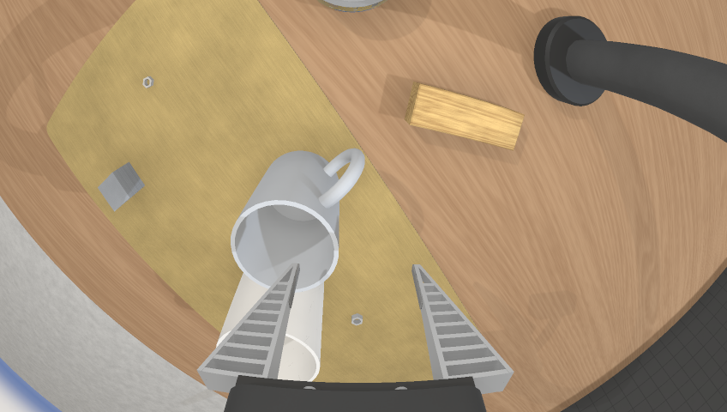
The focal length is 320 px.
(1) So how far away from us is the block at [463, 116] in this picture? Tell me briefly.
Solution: Looks like 0.253m.
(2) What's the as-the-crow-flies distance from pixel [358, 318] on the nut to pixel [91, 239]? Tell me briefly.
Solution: It comes to 0.36m.
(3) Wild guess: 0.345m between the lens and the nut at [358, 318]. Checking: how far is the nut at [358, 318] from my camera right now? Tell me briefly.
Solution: Maybe 0.366m.
